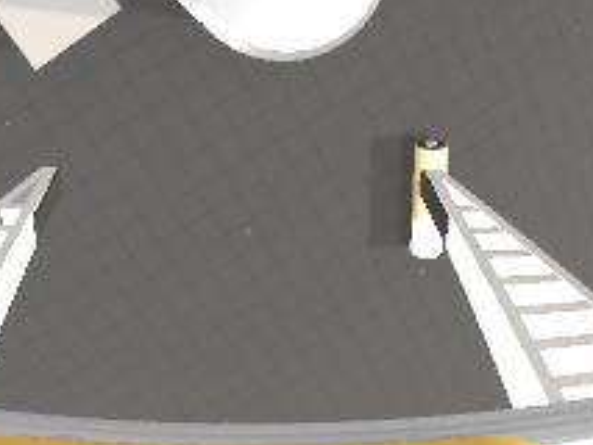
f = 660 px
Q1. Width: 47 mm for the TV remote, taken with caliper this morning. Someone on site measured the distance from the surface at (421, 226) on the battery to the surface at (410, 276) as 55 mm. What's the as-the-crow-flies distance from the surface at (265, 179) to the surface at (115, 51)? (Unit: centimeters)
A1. 13.1 cm.

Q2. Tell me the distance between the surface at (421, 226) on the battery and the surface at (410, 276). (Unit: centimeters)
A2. 5.5 cm.

